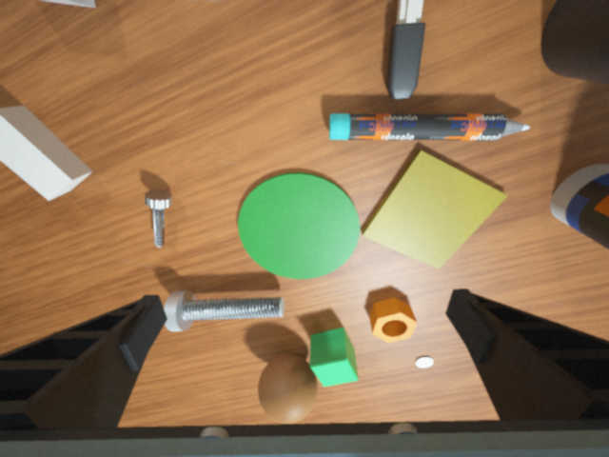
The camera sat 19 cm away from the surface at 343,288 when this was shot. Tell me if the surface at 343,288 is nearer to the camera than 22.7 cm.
Yes
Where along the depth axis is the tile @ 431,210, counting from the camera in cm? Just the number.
15.2
